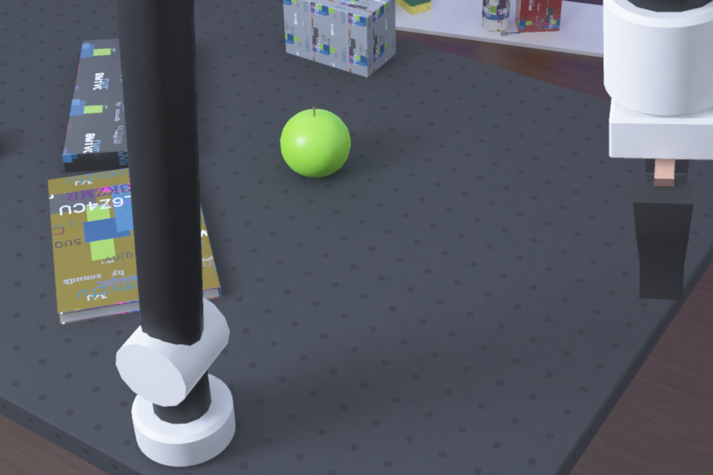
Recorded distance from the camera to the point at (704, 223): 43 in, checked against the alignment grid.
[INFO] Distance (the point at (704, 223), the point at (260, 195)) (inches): 16
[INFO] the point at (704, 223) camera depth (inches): 43
